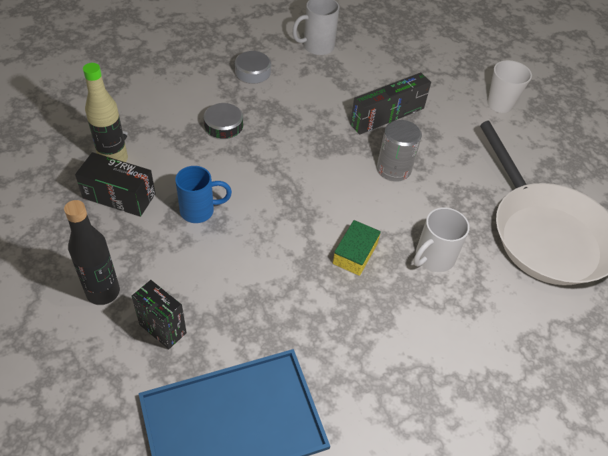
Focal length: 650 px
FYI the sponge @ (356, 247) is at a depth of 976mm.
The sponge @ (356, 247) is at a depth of 976mm.
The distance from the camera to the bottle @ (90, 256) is 835mm.
